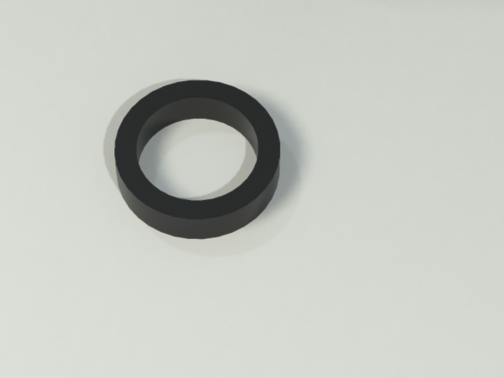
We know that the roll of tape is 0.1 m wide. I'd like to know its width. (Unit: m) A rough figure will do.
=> 0.1 m
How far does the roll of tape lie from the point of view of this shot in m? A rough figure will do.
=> 1.2 m
